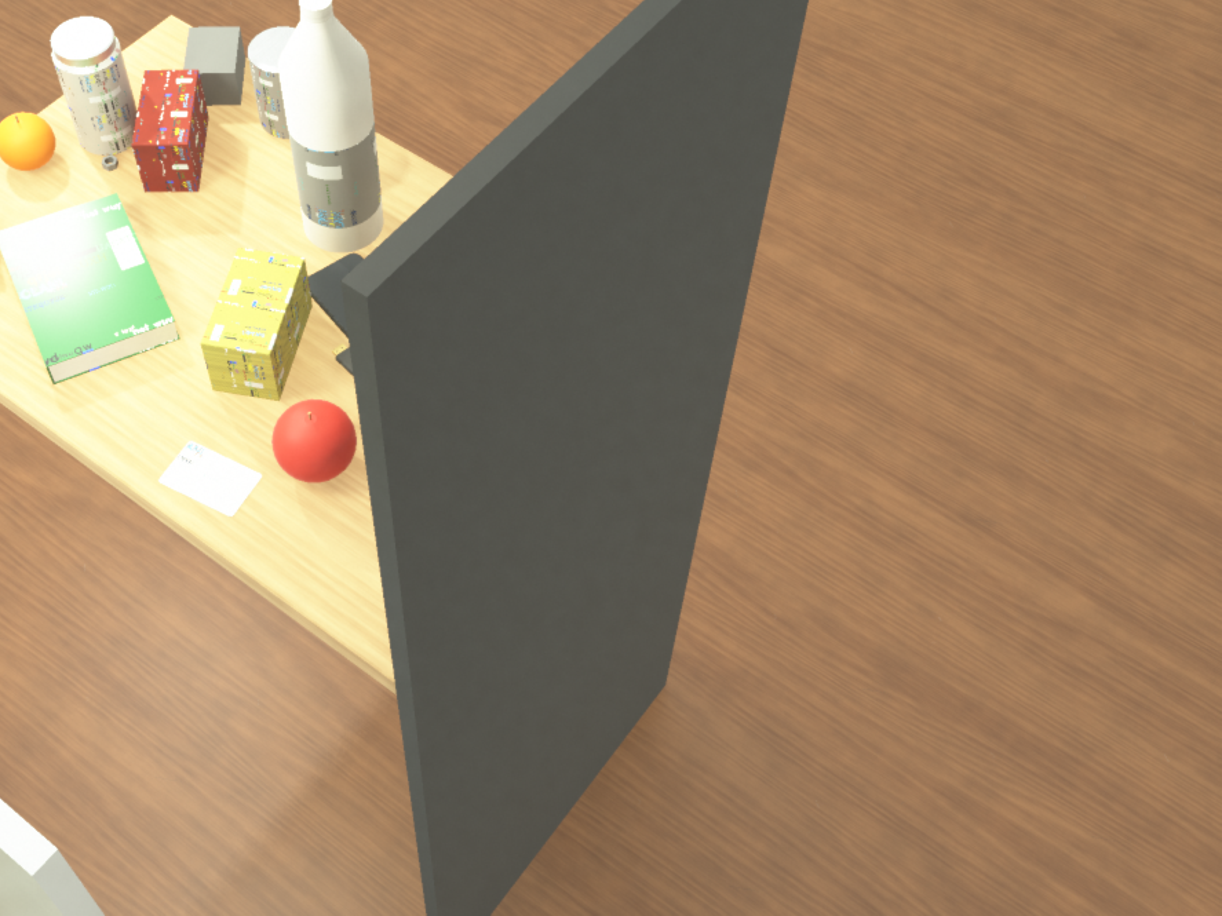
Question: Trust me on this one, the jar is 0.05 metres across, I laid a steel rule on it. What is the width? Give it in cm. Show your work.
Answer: Real size ~ 5.0 cm (from the question)
So the width is 5.0 cm.
